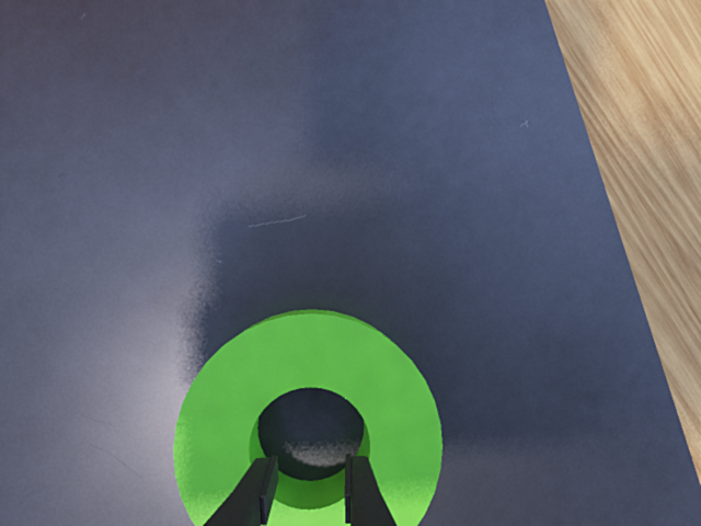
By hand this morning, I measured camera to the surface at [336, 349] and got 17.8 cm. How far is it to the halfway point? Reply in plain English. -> Going by the figure you gave, it's 8.9 cm.
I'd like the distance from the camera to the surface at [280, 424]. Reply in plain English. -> Depth: 20.1 cm.
